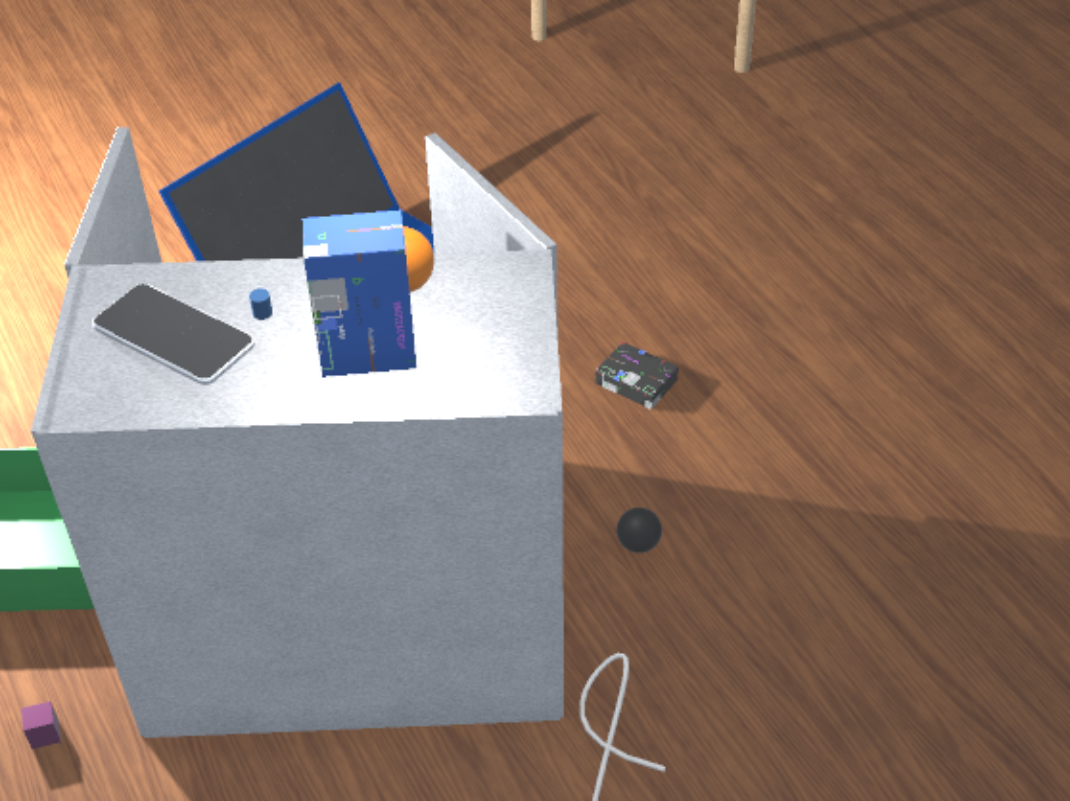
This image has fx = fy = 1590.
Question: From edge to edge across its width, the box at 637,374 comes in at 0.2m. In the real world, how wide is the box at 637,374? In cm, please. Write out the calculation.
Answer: Actual span = 20.0 cm (from the question)
There's nothing to calculate: the width is 20.0 cm.
